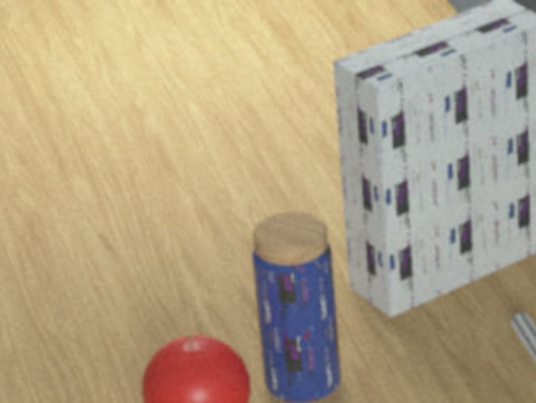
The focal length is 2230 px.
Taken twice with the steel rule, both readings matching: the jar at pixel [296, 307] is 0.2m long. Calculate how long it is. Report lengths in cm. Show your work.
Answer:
Real span ≈ 20.0 cm (from the question)
So the length is 20.0 cm.
